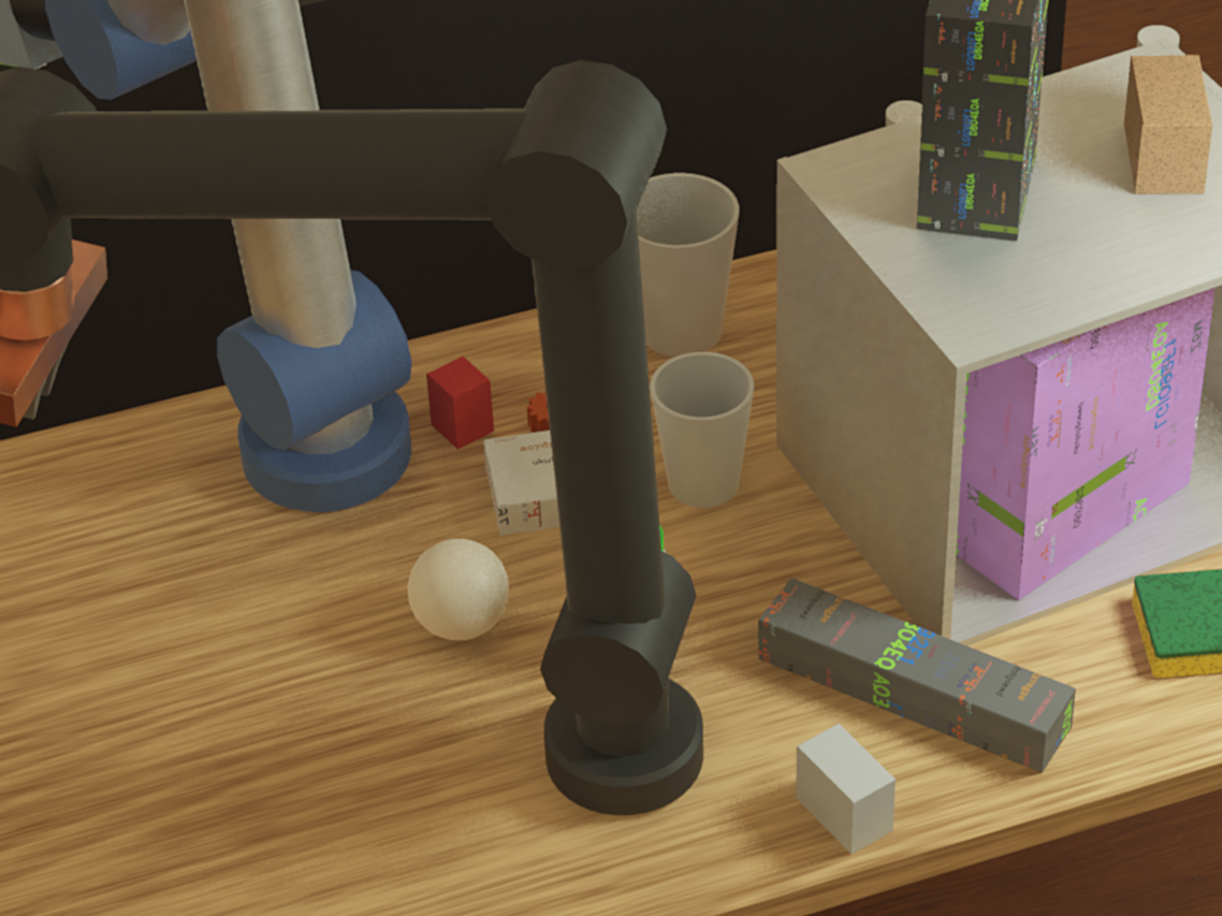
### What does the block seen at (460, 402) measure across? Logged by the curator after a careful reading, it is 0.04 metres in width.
0.04 metres

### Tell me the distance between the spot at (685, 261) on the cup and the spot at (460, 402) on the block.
approximately 0.17 metres

